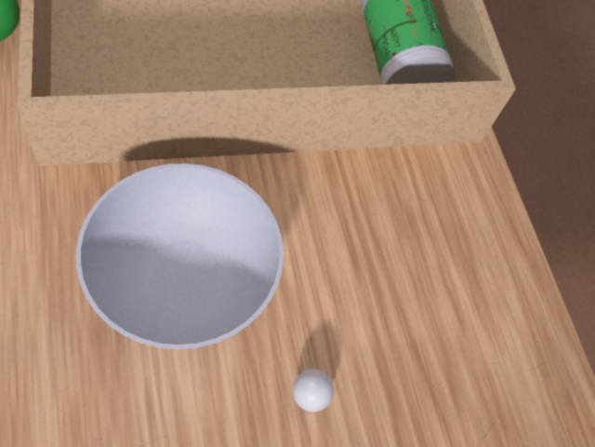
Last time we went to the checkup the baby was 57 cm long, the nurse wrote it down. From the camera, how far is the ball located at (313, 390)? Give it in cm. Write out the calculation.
Actual span ≈ 2.7 cm
Opposite edges: (293, 390), (333, 390)
Apparent span = 333 − 293 = 40 px
Focal length ≈ 670 px
Distance from the camera = focal length × actual span ÷ apparent span = 670 × 2.7 ÷ 40 = 45.2 cm
